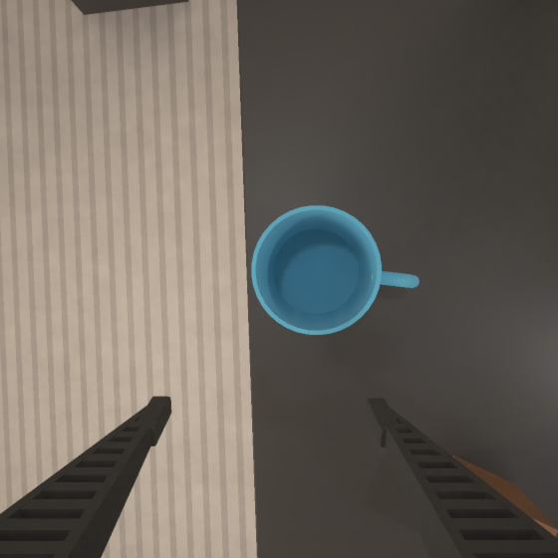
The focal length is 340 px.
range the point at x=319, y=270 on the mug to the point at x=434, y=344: 13 cm
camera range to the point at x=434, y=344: 33 cm
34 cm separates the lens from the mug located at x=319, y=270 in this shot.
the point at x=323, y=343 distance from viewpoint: 34 cm
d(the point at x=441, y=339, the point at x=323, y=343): 11 cm
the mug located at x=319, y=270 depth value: 34 cm
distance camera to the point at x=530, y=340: 32 cm
